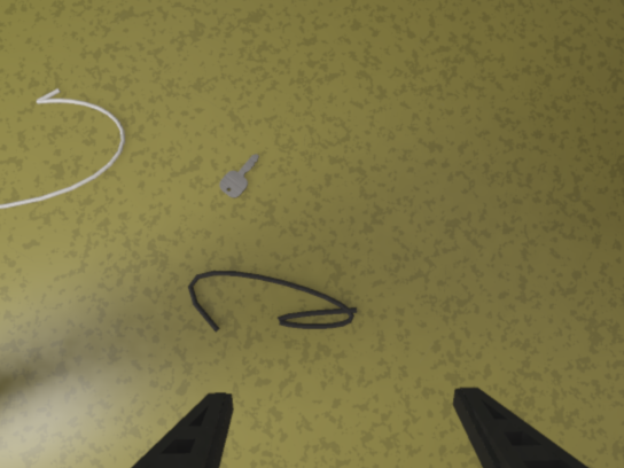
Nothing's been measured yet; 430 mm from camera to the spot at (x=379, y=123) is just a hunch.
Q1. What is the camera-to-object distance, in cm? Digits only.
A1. 32.4

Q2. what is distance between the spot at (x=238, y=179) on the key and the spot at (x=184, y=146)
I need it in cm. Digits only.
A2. 6.1

